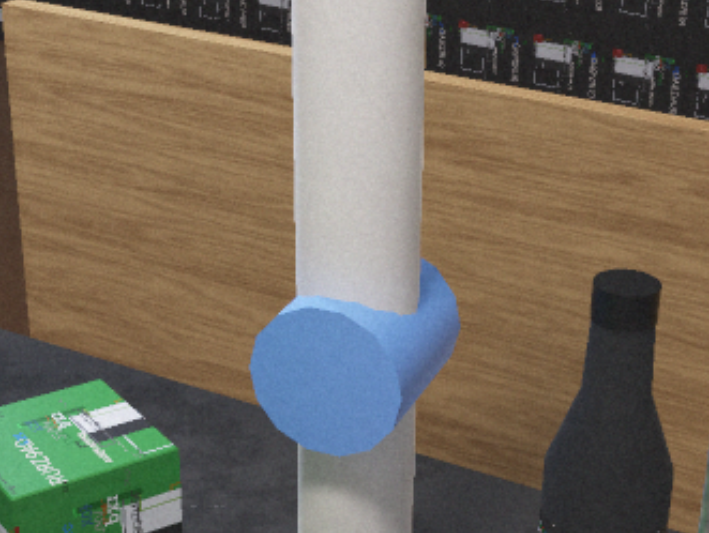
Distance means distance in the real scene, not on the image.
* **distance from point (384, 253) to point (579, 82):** 313.8 centimeters.
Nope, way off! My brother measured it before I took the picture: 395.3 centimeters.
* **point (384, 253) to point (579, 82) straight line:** 395.3 centimeters.
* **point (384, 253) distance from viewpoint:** 80.4 centimeters.
